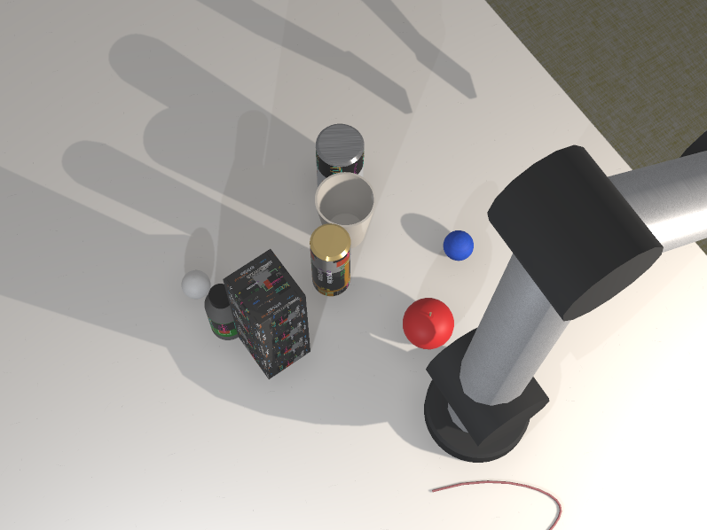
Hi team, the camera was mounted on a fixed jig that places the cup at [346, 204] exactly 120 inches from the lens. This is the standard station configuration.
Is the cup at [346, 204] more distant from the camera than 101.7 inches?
yes
